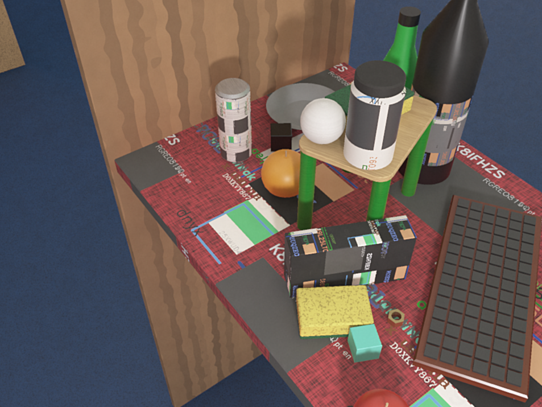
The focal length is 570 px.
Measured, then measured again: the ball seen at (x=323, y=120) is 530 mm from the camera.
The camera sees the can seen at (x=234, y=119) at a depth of 677 mm.
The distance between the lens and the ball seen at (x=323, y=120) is 530 mm.
